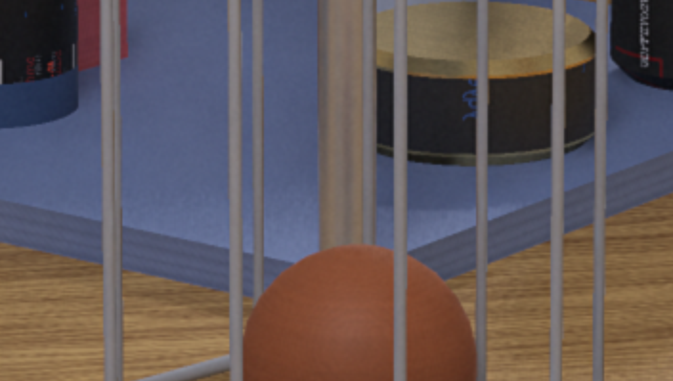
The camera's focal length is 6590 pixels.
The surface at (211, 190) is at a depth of 2.09 metres.
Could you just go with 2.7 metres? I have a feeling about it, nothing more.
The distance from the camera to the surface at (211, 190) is 2.09 metres.
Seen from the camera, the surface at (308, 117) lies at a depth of 2.17 metres.
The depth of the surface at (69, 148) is 2.14 metres.
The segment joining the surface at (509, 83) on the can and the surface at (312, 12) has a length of 0.21 metres.
